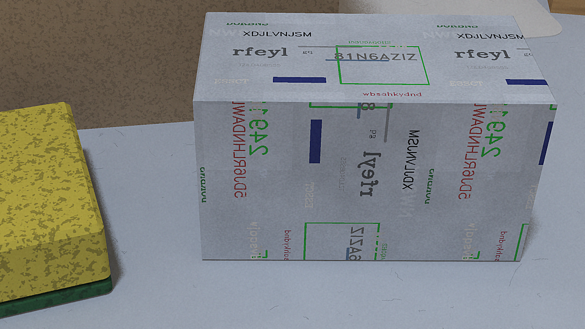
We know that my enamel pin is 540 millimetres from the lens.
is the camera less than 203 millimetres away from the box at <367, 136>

No

